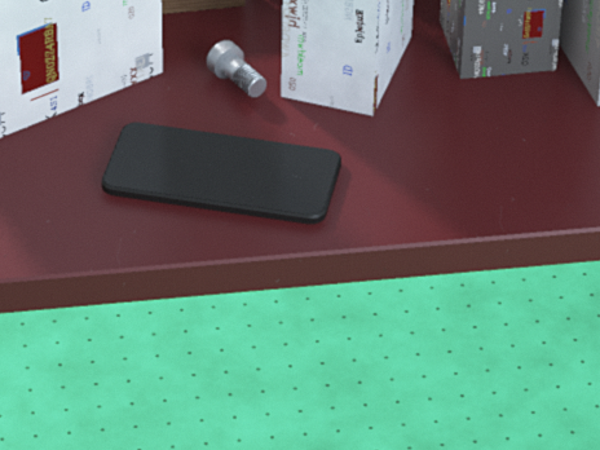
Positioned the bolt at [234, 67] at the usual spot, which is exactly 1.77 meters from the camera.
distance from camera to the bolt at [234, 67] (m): 1.77
